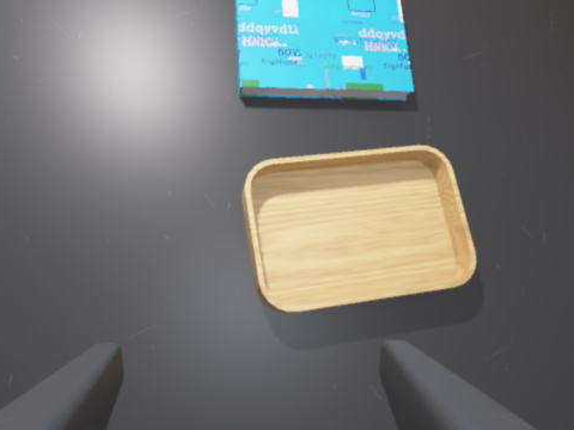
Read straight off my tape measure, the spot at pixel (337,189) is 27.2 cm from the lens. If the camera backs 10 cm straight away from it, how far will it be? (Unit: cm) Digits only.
37.2

